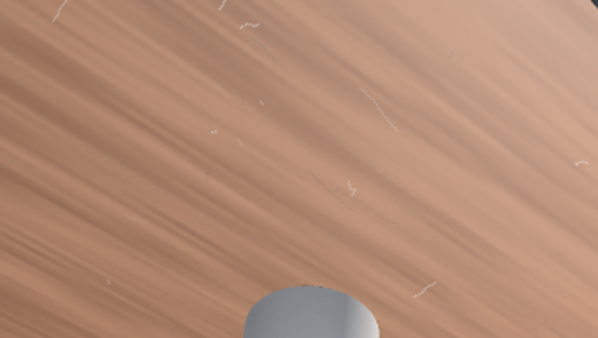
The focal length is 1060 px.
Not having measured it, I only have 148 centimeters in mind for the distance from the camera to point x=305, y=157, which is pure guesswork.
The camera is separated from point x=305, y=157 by 25 centimeters.
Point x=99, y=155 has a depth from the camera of 25 centimeters.
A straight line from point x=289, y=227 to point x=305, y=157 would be 2 centimeters long.
